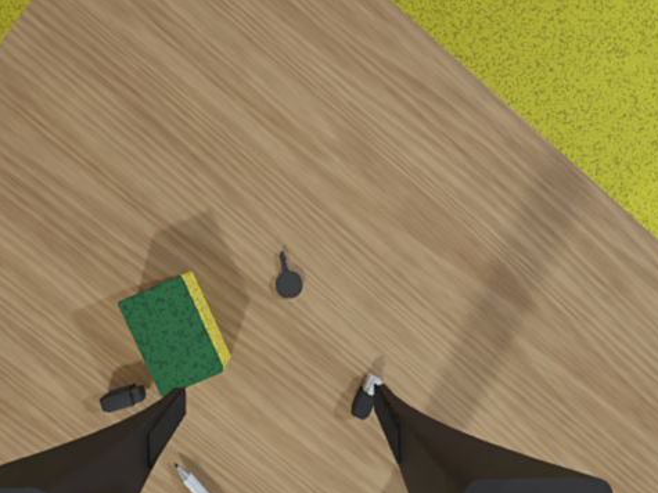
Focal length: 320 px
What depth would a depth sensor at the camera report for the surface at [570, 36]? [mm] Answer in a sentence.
That's 1010mm.

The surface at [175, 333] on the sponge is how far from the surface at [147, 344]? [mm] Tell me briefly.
Close to 26mm.

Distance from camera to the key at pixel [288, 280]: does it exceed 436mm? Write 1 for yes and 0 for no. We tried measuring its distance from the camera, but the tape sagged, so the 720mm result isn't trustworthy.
0

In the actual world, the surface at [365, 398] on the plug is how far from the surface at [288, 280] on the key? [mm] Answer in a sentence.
My estimate is 131mm.

